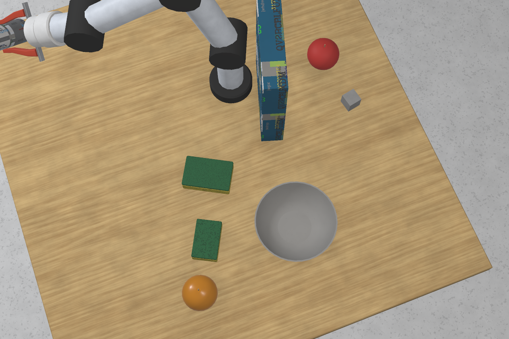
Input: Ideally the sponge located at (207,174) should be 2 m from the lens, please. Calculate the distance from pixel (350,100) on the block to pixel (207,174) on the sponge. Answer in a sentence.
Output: The distance is about 0.4 m.
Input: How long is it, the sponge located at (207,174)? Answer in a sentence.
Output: I make the sponge located at (207,174) about 0.1 m.
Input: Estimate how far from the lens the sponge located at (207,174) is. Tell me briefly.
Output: Roughly 1.6 m.
